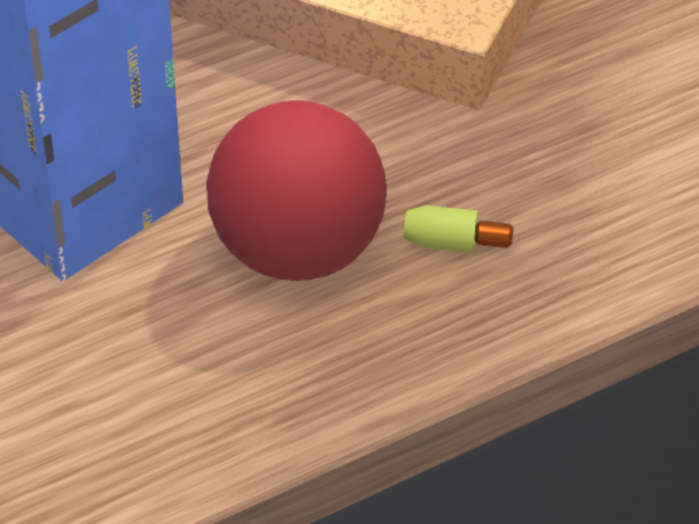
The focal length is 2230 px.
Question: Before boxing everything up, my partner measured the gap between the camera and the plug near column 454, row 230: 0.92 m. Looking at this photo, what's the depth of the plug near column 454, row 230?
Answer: That's 0.92 m.

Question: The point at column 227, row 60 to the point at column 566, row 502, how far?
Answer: It comes to 1.194 m.

